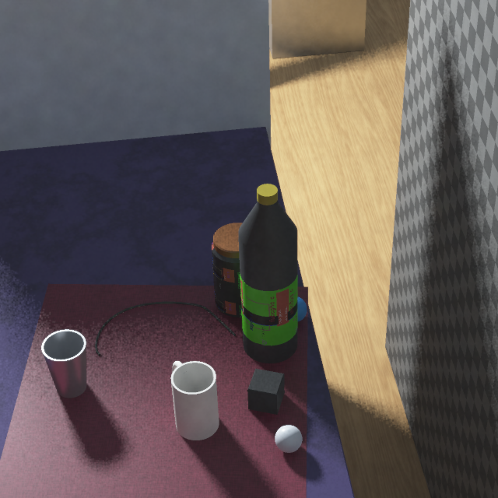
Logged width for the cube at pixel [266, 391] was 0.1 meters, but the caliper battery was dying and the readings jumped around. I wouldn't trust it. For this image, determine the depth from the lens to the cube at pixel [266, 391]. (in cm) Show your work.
Actual size ≈ 5.3 cm
Opposite edges: (248, 388), (283, 394)
Apparent size = √((283 − 248)² + (394 − 388)²) = 36 px
Focal length ≈ 1120 px
Depth = focal length × actual size ÷ apparent size = 1120 × 5.3 ÷ 36 = 164.9 cm
